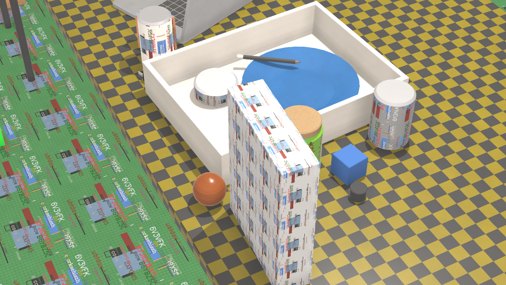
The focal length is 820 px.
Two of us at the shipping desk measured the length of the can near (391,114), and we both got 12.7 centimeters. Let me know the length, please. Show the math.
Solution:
True size = 12.7 cm, as given
No estimate is needed, so the answer is 12.7 cm.
